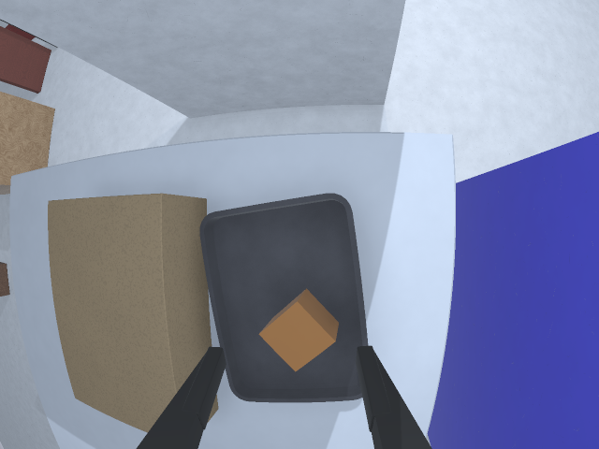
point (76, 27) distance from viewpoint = 16 inches
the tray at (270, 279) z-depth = 11 inches
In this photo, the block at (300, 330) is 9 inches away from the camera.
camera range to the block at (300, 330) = 9 inches
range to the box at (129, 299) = 9 inches
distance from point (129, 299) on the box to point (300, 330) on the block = 6 inches
